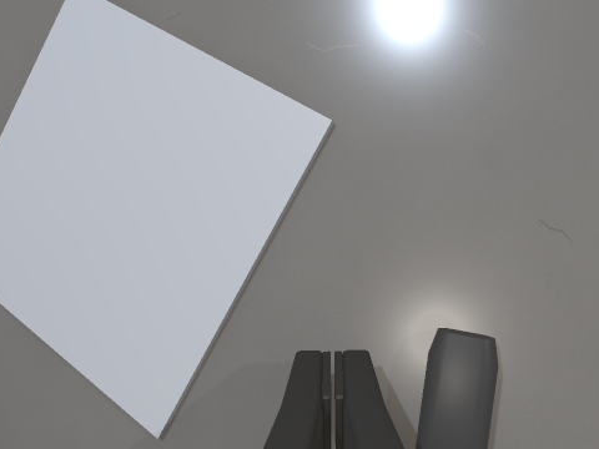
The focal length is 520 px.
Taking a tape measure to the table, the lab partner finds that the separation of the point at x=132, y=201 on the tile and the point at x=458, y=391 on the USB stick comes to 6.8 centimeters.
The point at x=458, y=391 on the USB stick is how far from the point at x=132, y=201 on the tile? In the real scene, the point at x=132, y=201 on the tile and the point at x=458, y=391 on the USB stick are separated by 6.8 centimeters, point to point.
